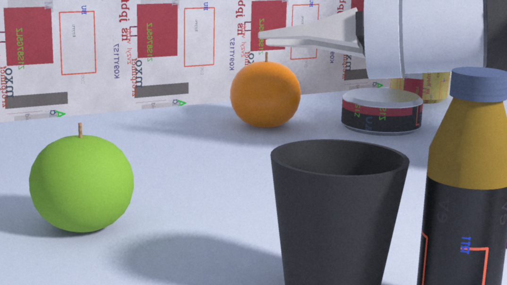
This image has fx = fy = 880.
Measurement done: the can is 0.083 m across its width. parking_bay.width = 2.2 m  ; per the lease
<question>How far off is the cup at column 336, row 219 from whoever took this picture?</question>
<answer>0.477 m from the camera.</answer>
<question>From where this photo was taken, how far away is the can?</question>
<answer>The depth is 0.892 m.</answer>
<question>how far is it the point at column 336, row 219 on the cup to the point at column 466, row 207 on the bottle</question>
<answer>It comes to 0.07 m.</answer>
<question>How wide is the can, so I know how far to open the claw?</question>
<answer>0.083 m wide.</answer>
